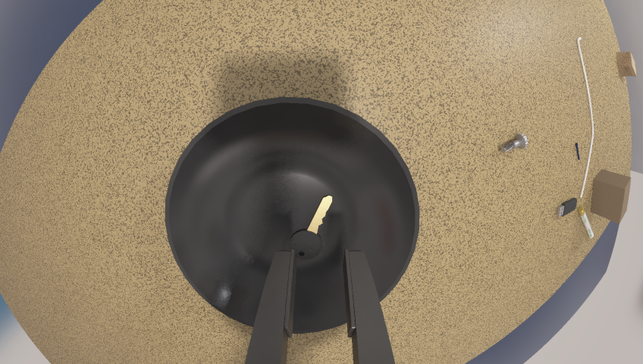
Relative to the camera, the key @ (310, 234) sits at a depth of 6.1 in.
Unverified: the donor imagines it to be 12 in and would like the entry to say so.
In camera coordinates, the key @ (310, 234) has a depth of 6.1 in.
